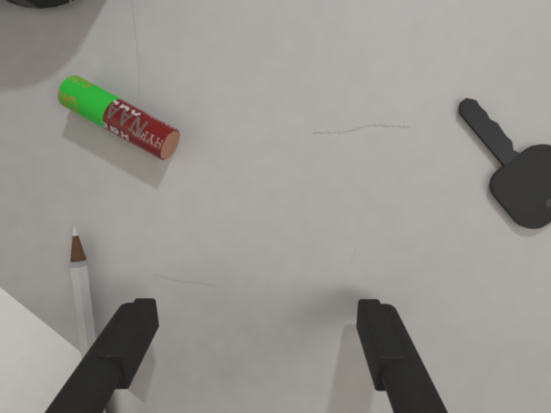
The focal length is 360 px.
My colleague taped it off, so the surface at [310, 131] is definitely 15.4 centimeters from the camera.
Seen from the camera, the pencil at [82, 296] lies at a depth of 16.8 centimeters.
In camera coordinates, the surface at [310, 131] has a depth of 15.4 centimeters.
